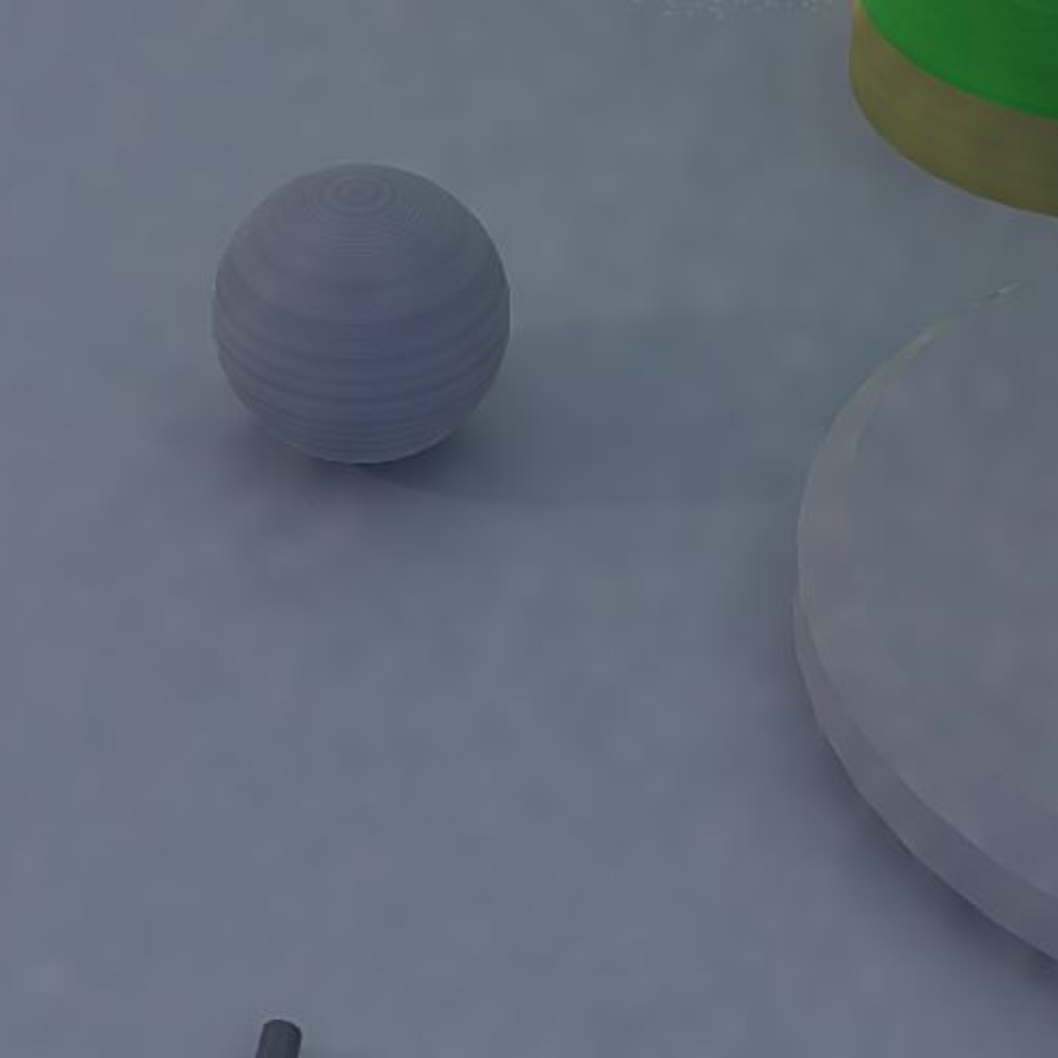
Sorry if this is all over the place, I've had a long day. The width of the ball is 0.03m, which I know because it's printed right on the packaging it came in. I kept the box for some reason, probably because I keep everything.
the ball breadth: 0.03m.
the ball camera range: 0.32m.
